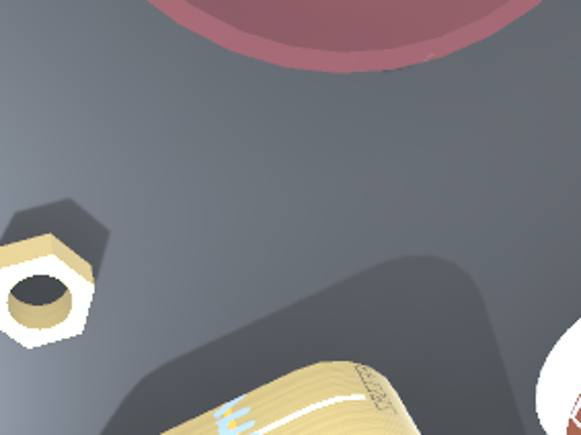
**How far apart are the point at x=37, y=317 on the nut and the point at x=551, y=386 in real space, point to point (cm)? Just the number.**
10.8

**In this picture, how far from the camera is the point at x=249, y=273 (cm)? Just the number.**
19.6

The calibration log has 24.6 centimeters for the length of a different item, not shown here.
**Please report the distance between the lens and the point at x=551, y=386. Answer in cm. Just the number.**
21.9

